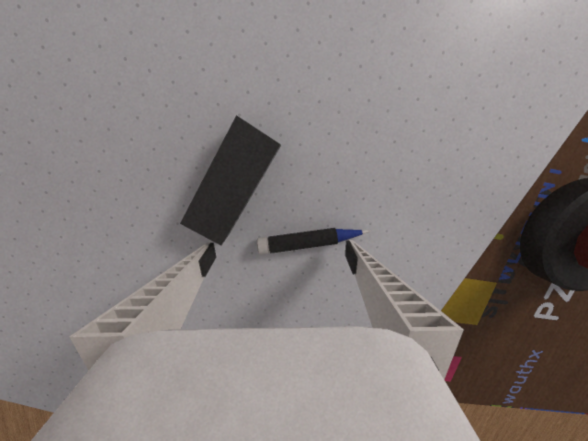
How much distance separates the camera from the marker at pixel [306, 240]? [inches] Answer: 6.5 inches.
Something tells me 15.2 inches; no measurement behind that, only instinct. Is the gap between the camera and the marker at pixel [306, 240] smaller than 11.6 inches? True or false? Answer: True
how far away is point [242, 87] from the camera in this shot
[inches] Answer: Approximately 5.8 inches.
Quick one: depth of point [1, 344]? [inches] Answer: I'd say 7.7 inches.
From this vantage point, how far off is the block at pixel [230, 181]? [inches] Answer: 5.6 inches.
